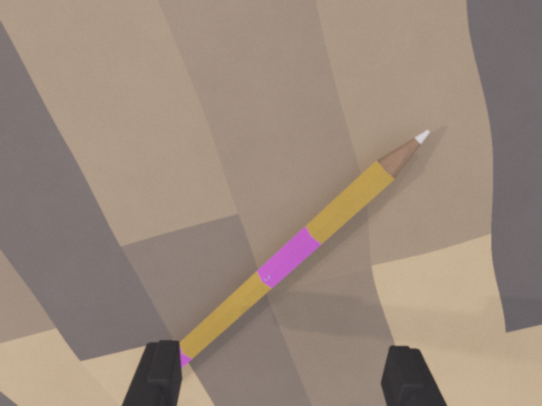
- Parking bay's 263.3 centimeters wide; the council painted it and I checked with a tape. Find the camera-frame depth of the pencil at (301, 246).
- About 14 centimeters.
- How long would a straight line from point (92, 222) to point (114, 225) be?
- About 0.7 centimeters.
